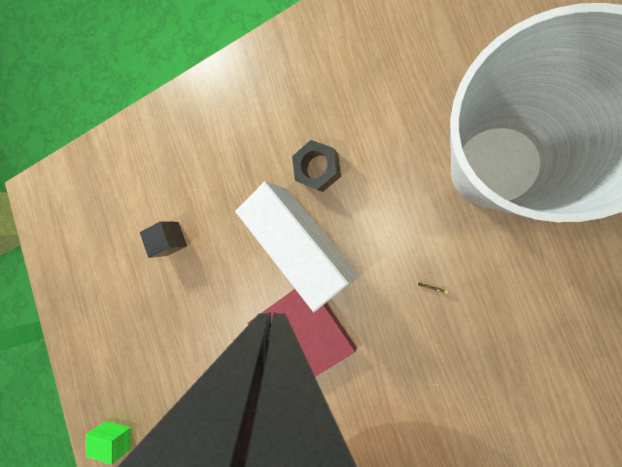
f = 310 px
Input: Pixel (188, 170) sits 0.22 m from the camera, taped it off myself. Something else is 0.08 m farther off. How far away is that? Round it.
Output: 0.3 m
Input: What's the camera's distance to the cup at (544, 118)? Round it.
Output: ~0.14 m
